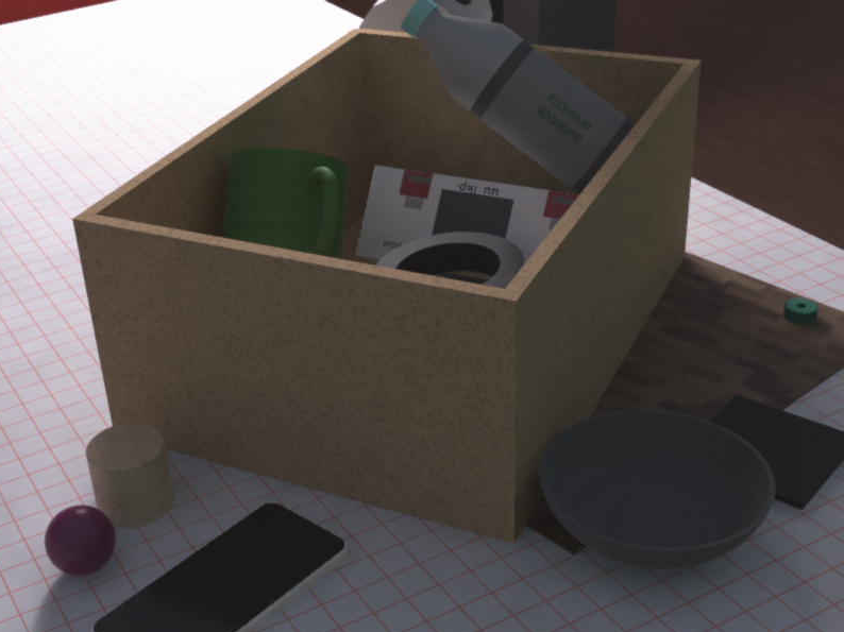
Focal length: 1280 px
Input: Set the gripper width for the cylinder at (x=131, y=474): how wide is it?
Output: 2 inches
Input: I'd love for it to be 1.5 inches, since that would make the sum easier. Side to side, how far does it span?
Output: 2 inches
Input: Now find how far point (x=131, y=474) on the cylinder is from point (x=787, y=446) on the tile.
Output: 16.6 inches
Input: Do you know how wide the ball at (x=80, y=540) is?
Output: 1.6 inches
